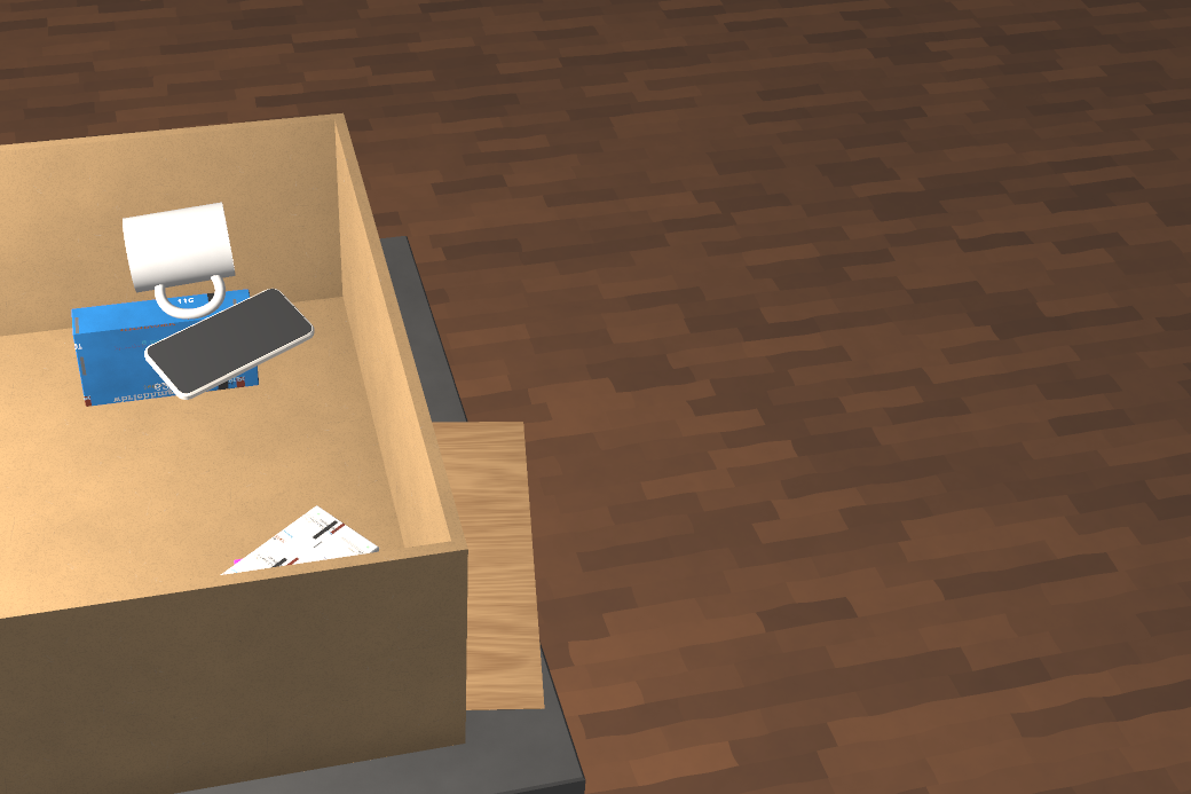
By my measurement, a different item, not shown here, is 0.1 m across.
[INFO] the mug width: 0.09 m.
